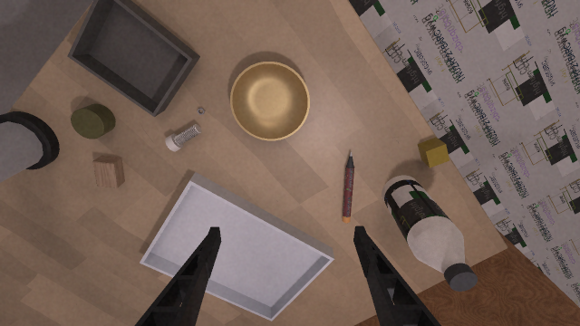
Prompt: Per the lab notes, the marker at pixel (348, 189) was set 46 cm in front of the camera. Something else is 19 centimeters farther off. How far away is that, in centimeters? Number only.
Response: 65

